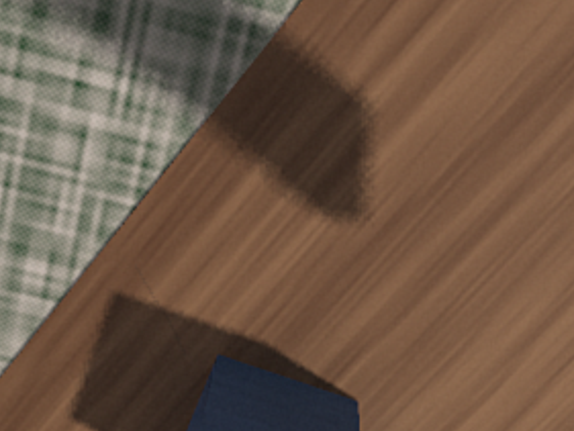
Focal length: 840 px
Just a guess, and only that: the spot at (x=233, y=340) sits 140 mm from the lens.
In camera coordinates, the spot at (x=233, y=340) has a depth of 169 mm.
